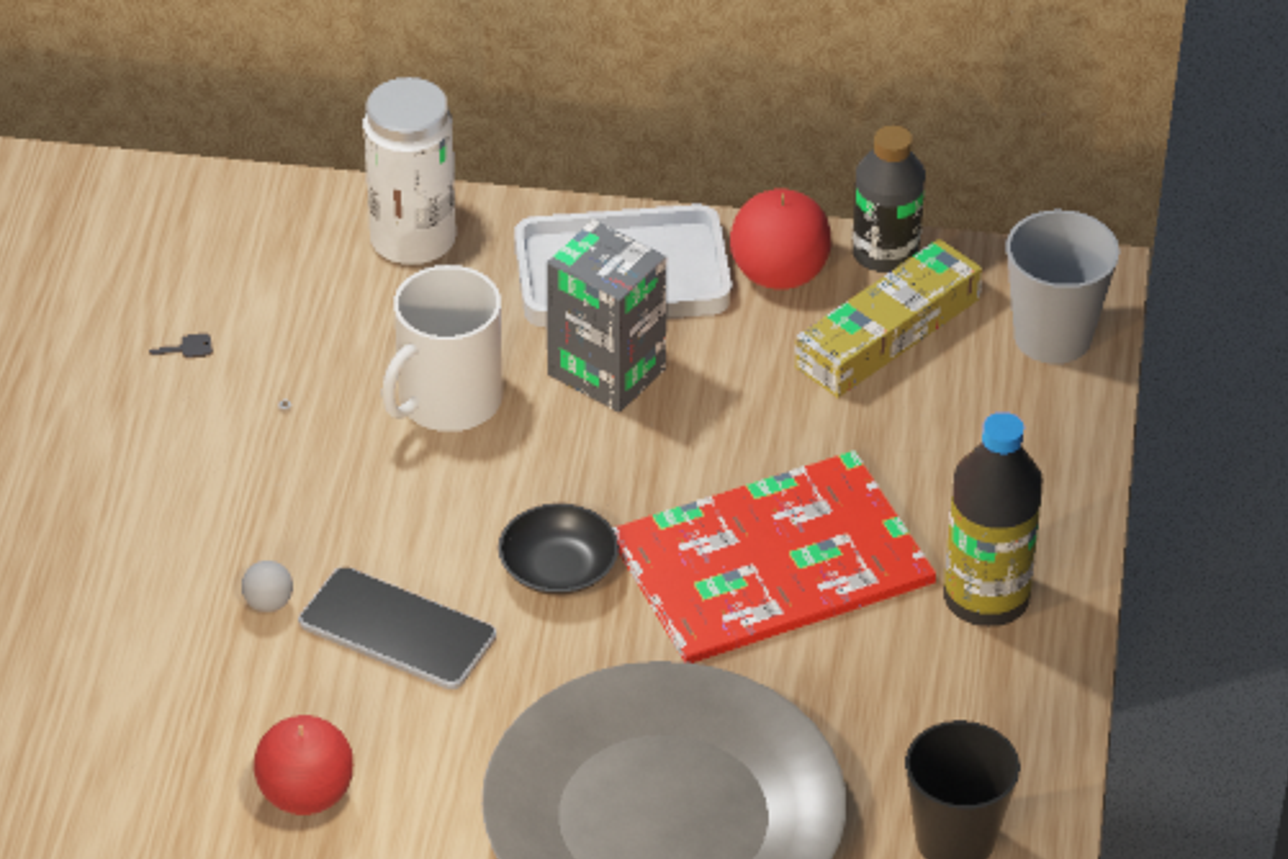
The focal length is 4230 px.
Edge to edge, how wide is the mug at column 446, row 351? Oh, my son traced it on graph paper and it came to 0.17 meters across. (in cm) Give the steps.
Actual size = 17.0 cm (from the question)
So the width is 17.0 cm.
